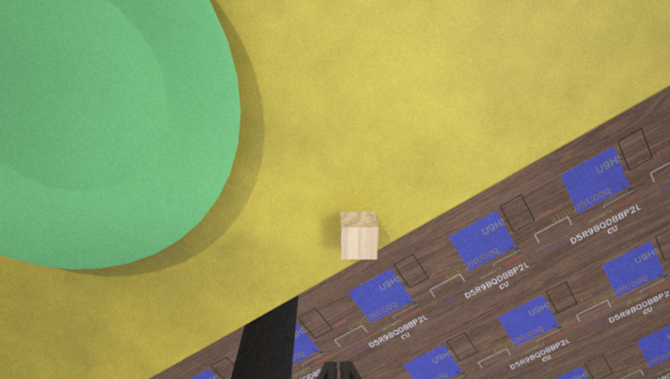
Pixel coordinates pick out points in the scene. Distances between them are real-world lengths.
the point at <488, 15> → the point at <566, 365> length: 59.2 inches
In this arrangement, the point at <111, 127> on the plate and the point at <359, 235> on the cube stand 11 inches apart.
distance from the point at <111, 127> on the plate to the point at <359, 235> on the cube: 11 inches
